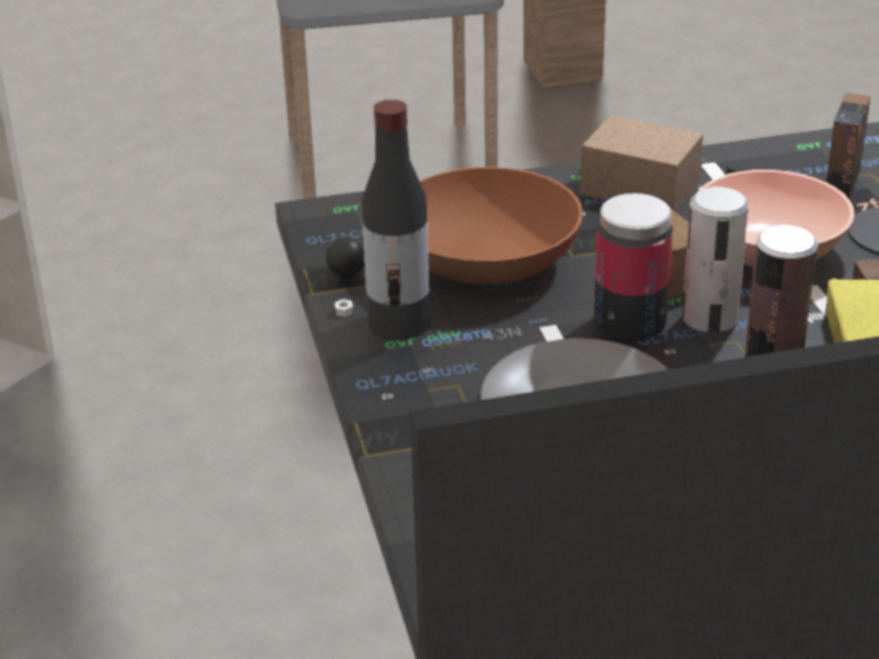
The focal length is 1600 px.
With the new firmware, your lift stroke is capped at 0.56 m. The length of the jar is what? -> 0.14 m
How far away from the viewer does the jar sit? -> 1.47 m
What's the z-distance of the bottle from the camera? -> 1.46 m
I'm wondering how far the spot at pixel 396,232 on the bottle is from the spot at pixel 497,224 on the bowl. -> 0.25 m
